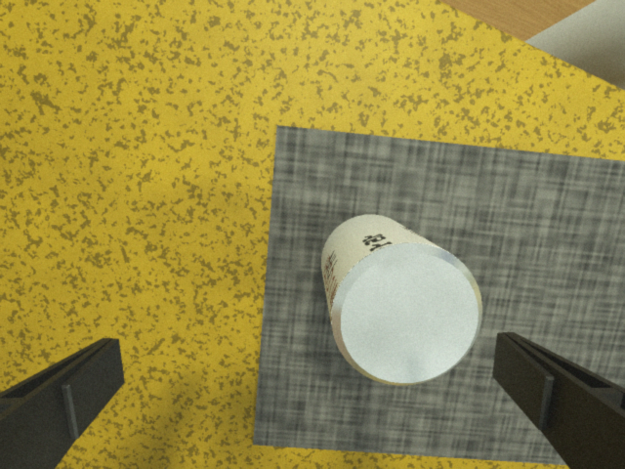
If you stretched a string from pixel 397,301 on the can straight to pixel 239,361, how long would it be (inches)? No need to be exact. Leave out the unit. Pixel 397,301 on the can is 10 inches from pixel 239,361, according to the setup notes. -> 10
